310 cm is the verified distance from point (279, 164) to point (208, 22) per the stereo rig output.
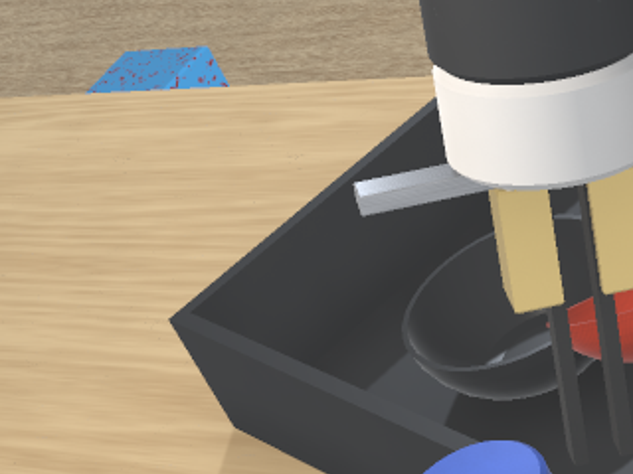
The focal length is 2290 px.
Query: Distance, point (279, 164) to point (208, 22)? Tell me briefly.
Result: 310 cm
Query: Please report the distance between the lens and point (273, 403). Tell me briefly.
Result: It's 140.6 cm away.
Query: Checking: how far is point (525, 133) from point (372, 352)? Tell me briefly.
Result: I get 73.9 cm.
